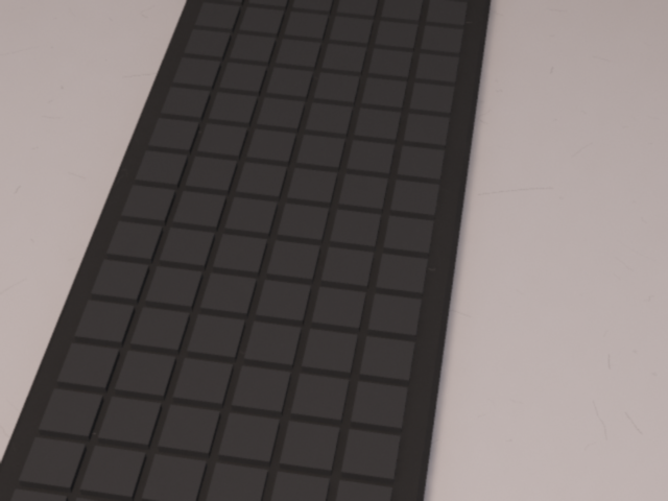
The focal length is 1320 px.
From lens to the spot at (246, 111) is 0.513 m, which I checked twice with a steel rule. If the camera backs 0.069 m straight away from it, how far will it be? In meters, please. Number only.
0.582
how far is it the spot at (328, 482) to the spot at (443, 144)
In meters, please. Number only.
0.158
